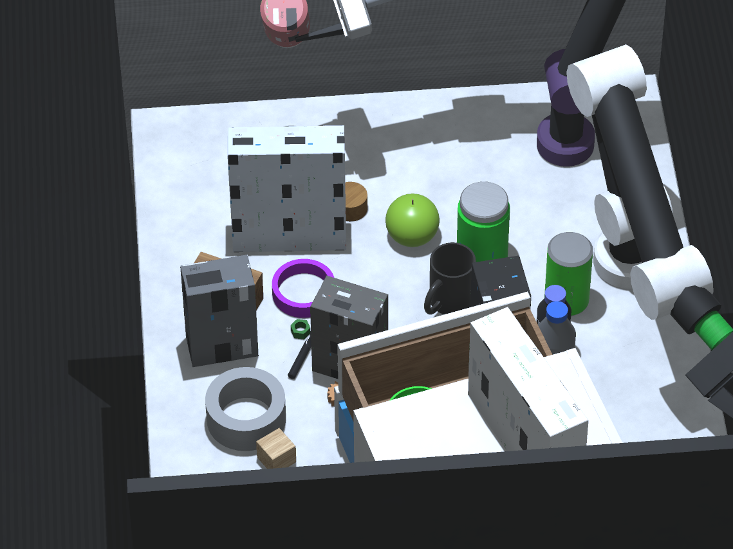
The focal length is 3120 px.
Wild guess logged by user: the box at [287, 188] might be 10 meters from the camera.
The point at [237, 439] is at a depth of 4.41 meters.
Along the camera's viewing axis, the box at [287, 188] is 4.55 meters out.
